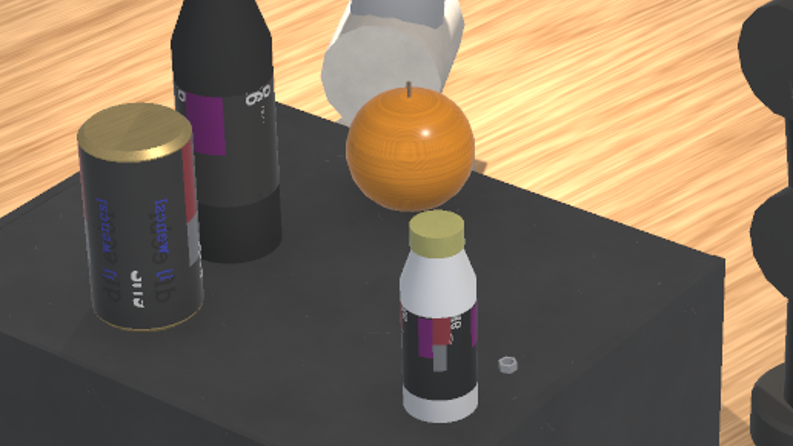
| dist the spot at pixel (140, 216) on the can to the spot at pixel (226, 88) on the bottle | 10 cm |
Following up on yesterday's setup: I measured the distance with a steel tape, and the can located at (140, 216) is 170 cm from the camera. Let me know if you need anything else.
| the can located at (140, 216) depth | 170 cm |
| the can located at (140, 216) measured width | 6 cm |
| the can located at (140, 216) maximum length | 13 cm |
